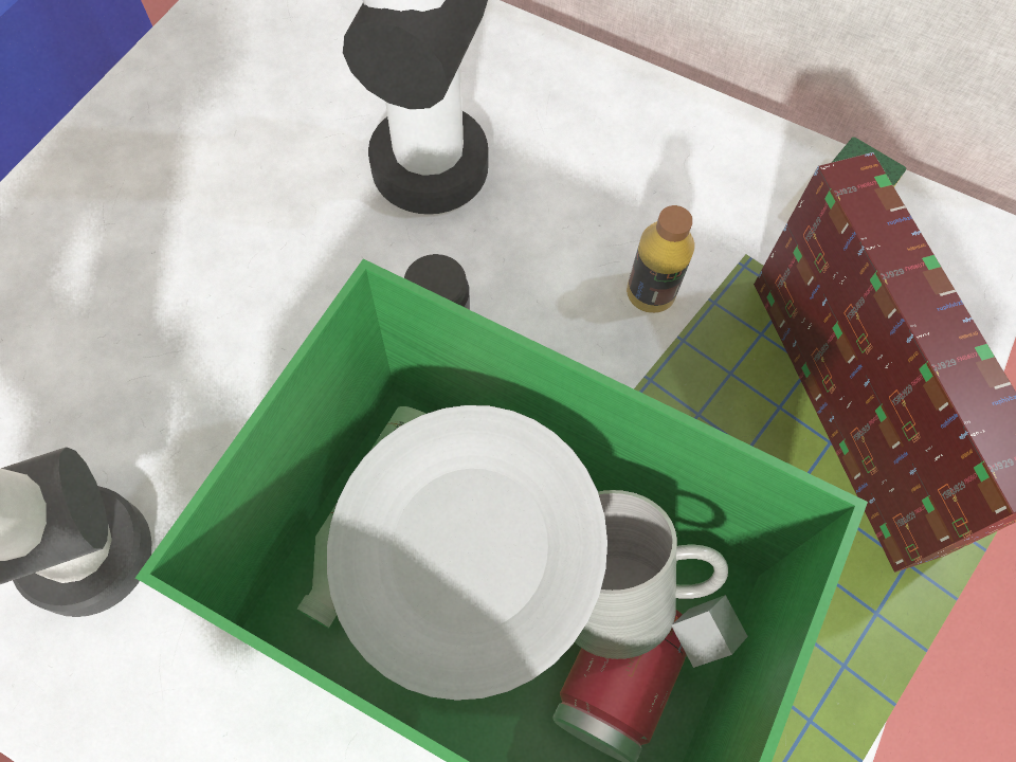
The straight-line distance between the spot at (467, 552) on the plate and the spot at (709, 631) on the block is 0.185 m.
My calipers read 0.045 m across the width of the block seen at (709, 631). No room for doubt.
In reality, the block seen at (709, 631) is 0.045 m wide.
